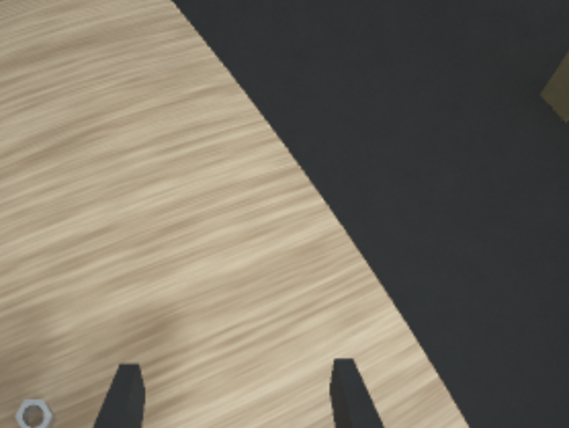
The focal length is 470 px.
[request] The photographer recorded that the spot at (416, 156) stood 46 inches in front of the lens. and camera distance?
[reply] 46 inches.
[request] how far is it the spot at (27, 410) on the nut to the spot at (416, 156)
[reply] 45.5 inches.
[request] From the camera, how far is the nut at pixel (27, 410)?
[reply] 4.2 inches.
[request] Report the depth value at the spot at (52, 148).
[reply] 6.4 inches.
